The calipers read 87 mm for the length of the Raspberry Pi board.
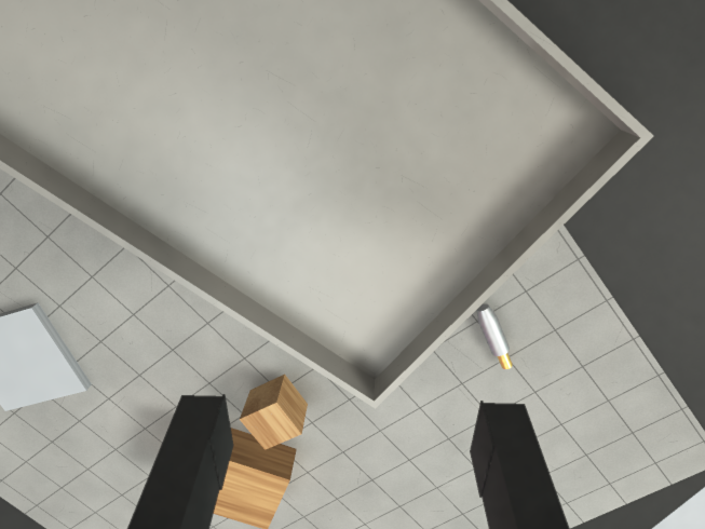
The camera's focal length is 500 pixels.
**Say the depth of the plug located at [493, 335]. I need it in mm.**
238

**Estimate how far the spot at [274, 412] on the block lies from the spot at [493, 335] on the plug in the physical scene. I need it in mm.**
114

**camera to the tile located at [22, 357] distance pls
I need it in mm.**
264

